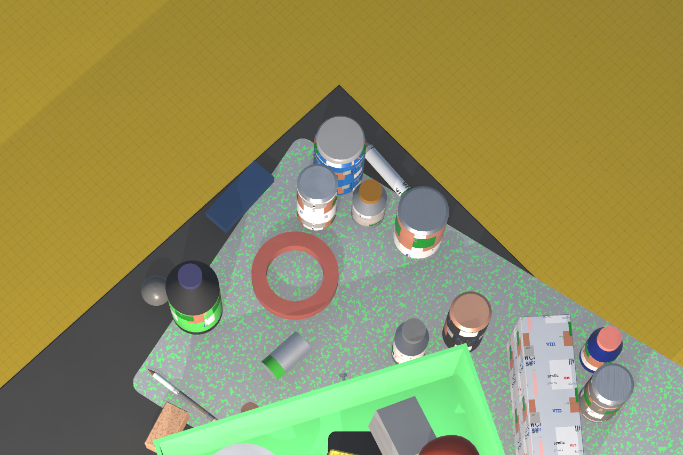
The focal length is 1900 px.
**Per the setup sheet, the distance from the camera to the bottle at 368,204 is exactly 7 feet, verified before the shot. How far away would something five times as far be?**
35 feet

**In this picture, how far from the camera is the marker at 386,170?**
roughly 7.2 feet

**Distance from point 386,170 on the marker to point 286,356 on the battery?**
roughly 0.8 feet

